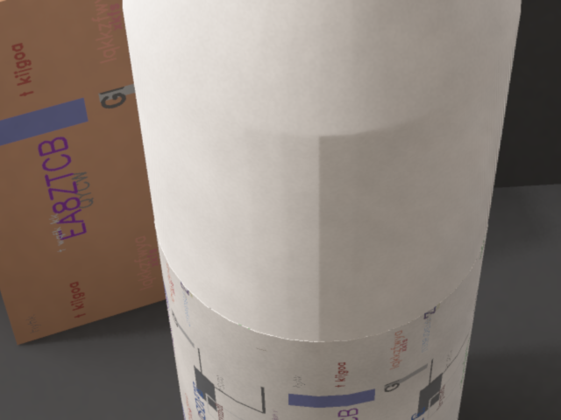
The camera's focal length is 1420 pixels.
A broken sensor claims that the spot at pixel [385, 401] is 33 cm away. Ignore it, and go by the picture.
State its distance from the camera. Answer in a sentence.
The spot at pixel [385, 401] has a depth from the camera of 37.7 cm.

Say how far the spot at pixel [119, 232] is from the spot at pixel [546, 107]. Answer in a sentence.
The vector from the spot at pixel [119, 232] to the spot at pixel [546, 107] has a length of 16.8 cm.

